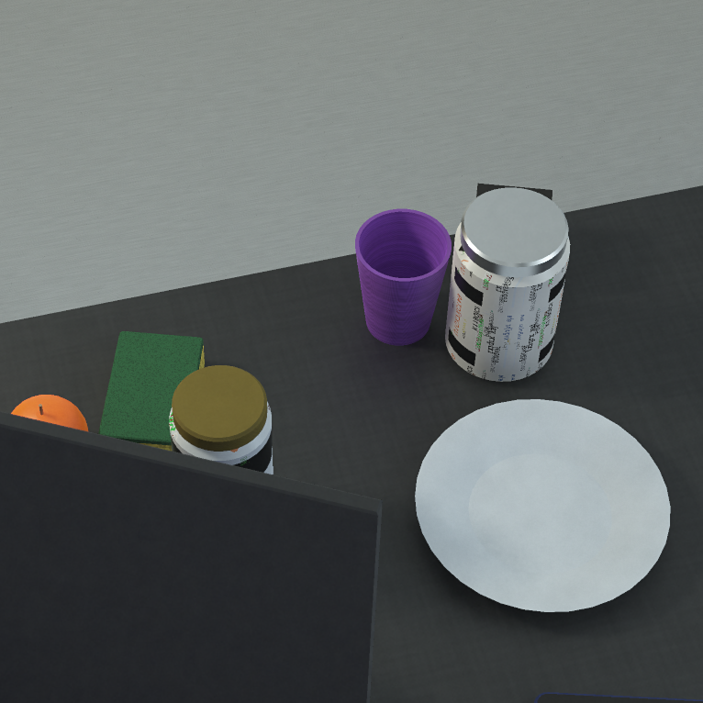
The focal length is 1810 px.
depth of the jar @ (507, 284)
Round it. 129 centimeters
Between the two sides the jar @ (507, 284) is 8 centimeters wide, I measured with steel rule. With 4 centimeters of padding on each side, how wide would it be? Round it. 16 centimeters
